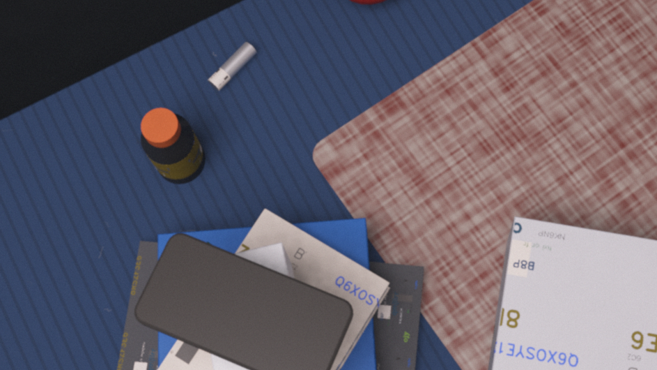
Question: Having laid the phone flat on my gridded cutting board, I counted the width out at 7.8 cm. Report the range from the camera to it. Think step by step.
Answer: Physical span = 7.8 cm (from the question)
Edges: (224, 359), (263, 266)
Apparent span = √((263 − 224)² + (359 − 266)²) = 101 px
Focal length ≈ 1160 px
Depth = focal length × physical span ÷ apparent span = 1160 × 7.8 ÷ 101 = 89.6 cm
